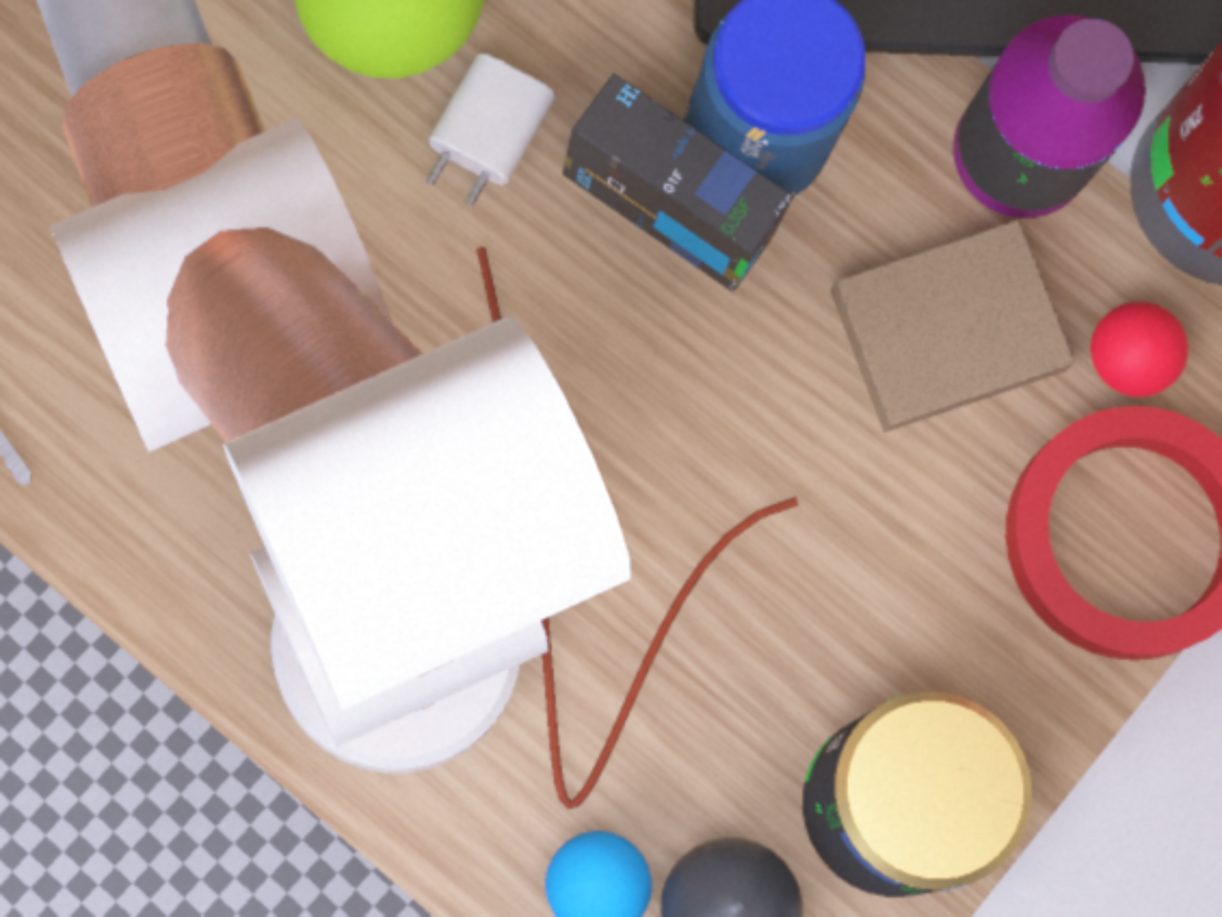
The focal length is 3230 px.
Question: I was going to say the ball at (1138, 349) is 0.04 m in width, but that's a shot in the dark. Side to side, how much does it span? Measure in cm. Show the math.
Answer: Depth: about 133.1 cm
Endpoints: (1091, 349), (1186, 349)
Size in pixels = 1186 - 1091 = 95 px
Actual size = depth * size in pixels / focal length = 133.1 * 95 / 3230 = 3.9 cm
